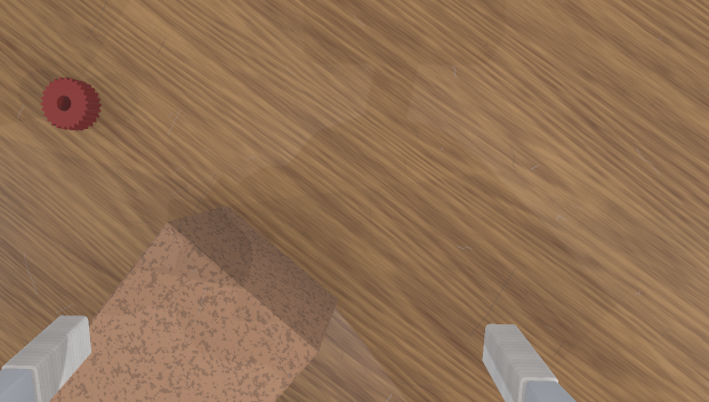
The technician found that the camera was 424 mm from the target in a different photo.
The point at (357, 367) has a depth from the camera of 210 mm.
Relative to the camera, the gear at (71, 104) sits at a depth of 199 mm.
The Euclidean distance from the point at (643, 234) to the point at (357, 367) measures 116 mm.
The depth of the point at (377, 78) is 201 mm.
